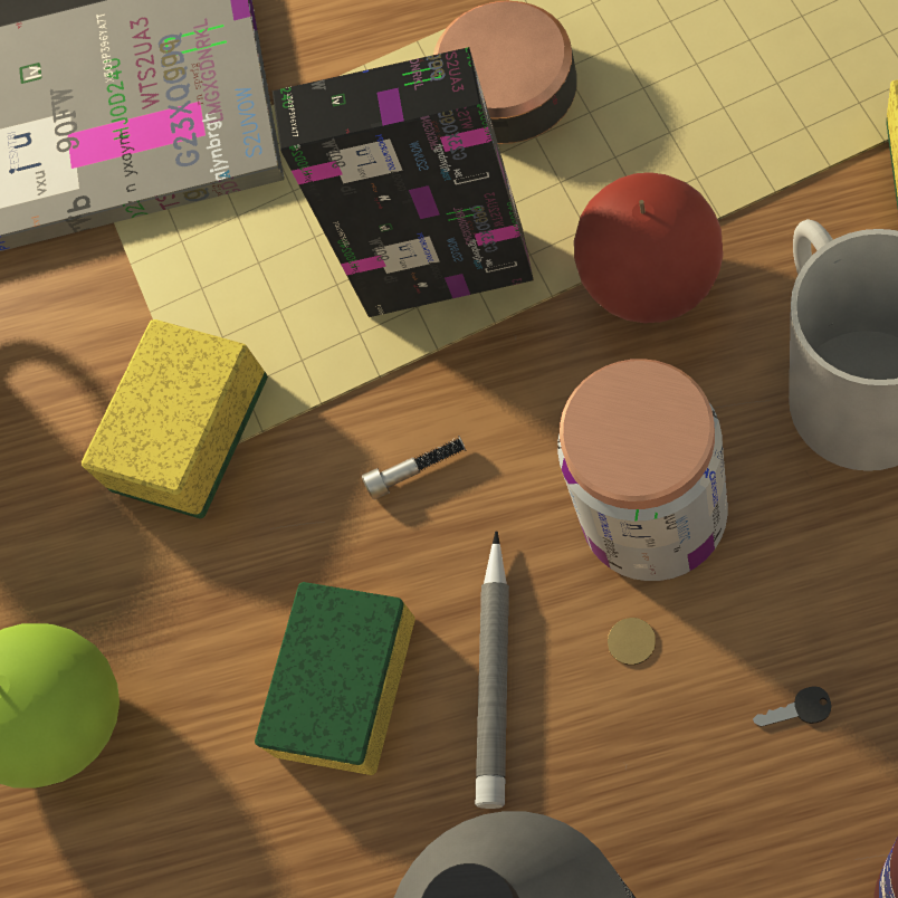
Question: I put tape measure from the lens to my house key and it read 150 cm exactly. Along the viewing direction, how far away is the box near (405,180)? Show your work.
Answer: Actual span ≈ 10.1 cm
Endpoints: (310, 206), (503, 163)
Span in the image = √((503 - 310)² + (206 - 163)²) = 198 px
Focal length ≈ 1540 px
Distance from the camera = focal length × actual span / span in the image = 1540 × 10.1 / 198 = 78.6 cm
